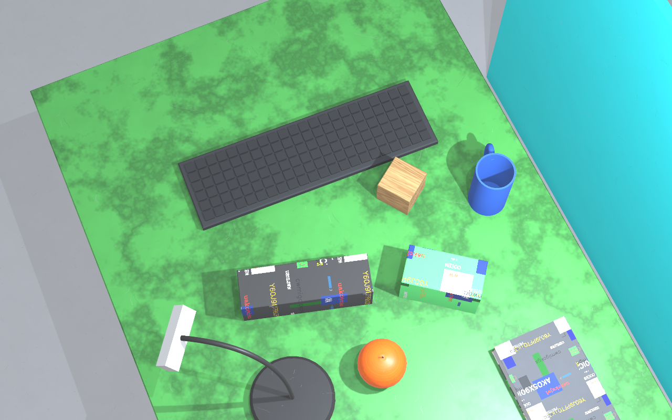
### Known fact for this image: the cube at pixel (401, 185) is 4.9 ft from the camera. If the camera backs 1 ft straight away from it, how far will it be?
5.9 ft.

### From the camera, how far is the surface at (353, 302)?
Approximately 4.8 ft.

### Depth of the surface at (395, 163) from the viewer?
Approximately 4.9 ft.

